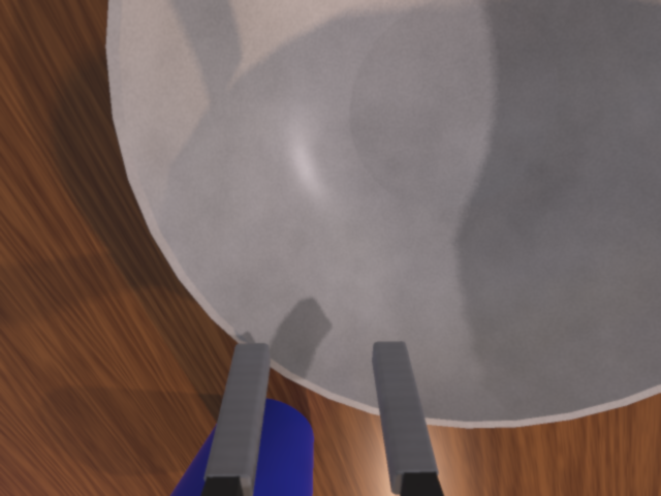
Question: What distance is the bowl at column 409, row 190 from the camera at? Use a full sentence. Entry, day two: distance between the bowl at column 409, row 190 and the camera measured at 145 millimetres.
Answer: The bowl at column 409, row 190 sits 145 millimetres from the camera.

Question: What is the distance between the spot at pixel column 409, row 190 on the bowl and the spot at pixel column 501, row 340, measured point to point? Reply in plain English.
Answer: Straight-line distance, the spot at pixel column 409, row 190 on the bowl to the spot at pixel column 501, row 340: 60 millimetres.

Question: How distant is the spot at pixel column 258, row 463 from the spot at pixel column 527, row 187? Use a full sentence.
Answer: The straight-line distance between the spot at pixel column 527, row 187 and the spot at pixel column 258, row 463 is 154 millimetres.

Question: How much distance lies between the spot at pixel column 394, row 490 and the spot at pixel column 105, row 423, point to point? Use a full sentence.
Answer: The straight-line distance between the spot at pixel column 394, row 490 and the spot at pixel column 105, row 423 is 216 millimetres.

